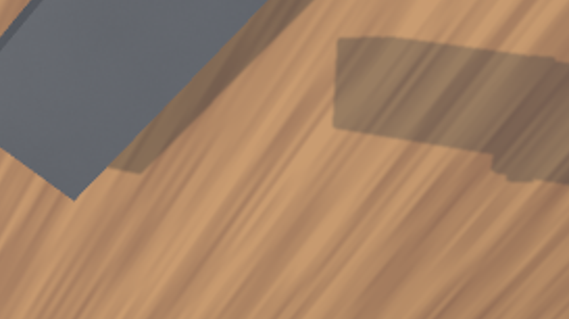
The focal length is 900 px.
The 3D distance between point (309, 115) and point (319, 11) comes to 27mm.
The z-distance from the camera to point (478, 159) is 240mm.
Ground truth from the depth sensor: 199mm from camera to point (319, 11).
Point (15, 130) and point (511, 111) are 112mm apart.
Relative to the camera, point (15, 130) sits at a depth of 184mm.
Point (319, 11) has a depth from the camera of 199mm.
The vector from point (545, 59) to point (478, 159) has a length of 27mm.
